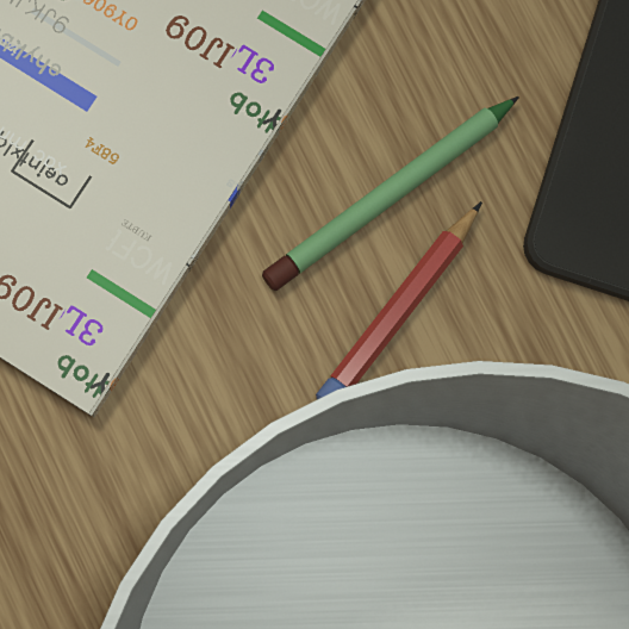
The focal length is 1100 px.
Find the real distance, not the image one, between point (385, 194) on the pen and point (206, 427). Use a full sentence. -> From point (385, 194) on the pen to point (206, 427) it is 4 in.
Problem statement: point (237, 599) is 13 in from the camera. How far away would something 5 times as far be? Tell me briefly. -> That comes to 65 in.
